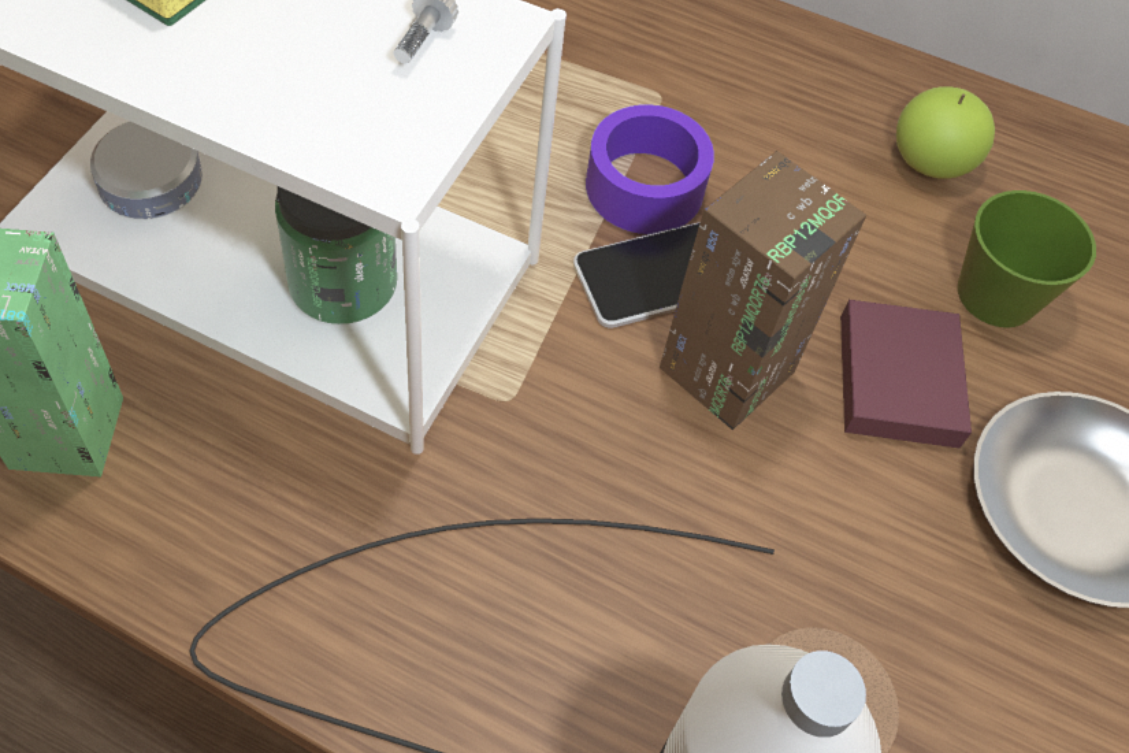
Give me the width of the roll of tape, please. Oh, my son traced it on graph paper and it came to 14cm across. 14cm.
